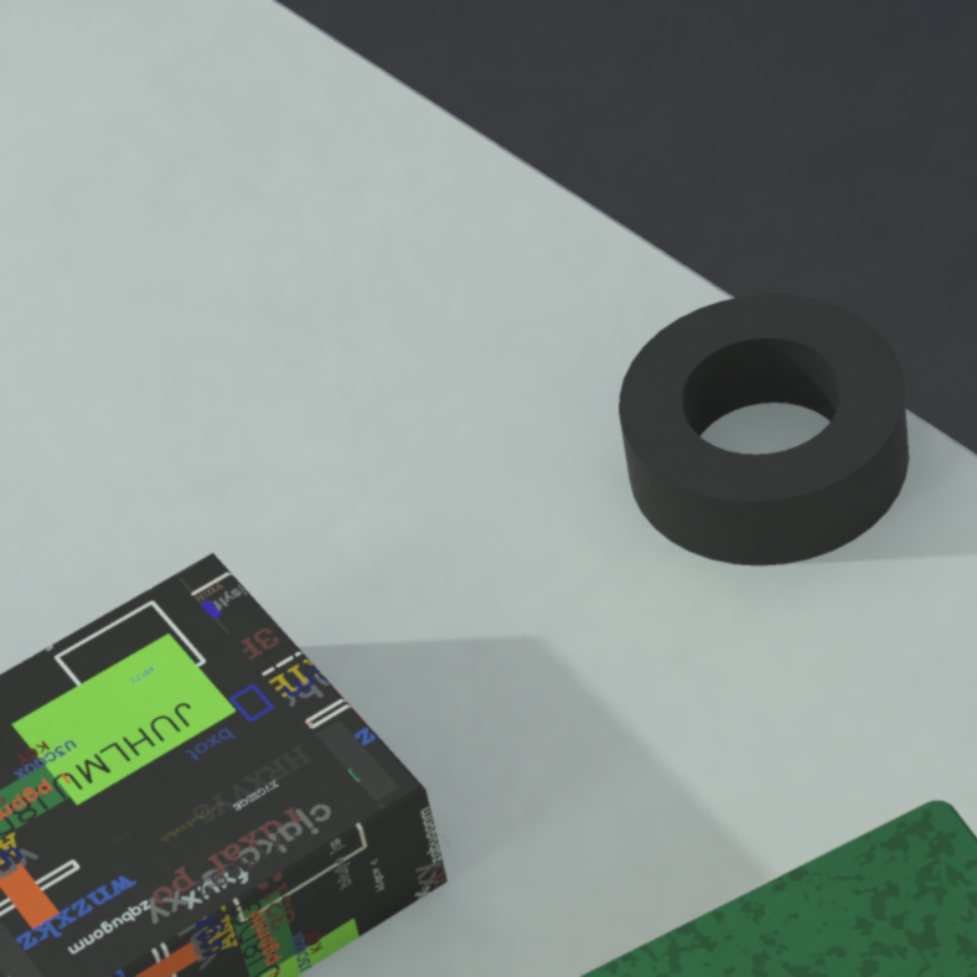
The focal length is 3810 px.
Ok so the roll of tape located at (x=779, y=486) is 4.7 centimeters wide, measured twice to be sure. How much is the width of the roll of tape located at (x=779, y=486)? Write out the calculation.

Actual size ≈ 4.7 cm, as given
Answer: 4.7 cm
